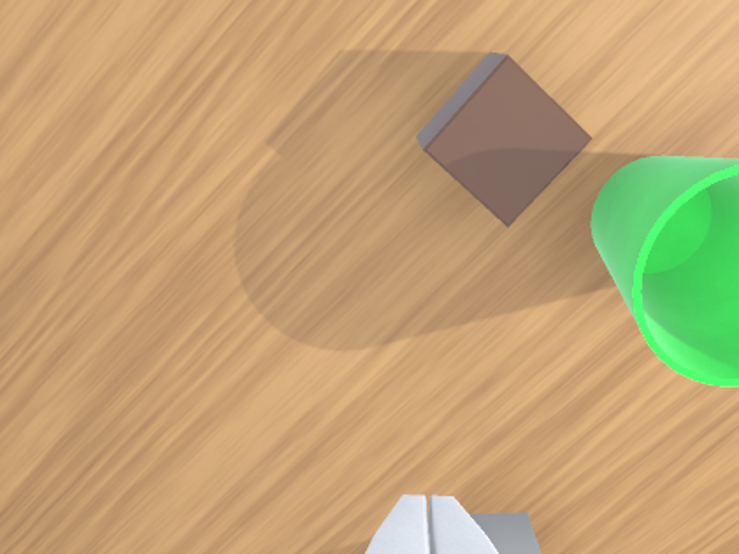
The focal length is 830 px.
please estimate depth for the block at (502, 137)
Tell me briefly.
Somewhere near 346 millimetres.
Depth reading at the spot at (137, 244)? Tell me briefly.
Close to 407 millimetres.
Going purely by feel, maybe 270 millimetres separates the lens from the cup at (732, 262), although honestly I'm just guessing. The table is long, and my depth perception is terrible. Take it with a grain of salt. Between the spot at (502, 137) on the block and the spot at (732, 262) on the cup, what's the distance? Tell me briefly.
About 125 millimetres apart.
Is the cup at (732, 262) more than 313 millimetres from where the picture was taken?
yes
